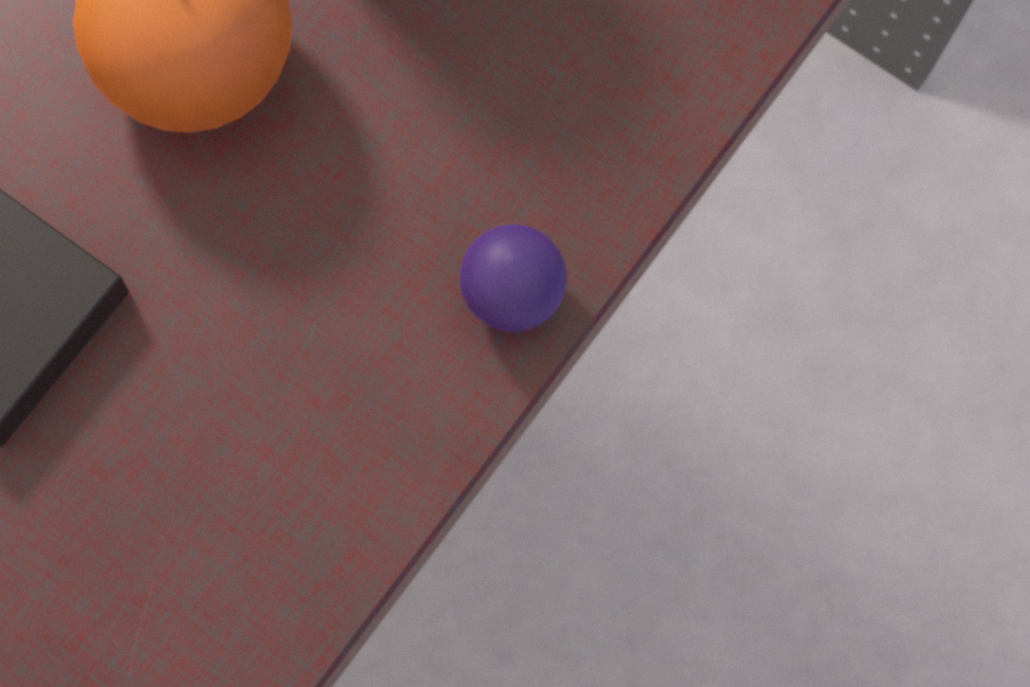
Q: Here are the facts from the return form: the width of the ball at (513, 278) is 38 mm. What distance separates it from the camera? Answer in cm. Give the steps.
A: True size = 3.8 cm, as given
Edge pixels: (460, 278), (566, 278)
Size in pixels = 566 − 460 = 106 px
Focal length ≈ 1860 px
Depth = focal length × true size / size in pixels = 1860 × 3.8 / 106 = 66.7 cm
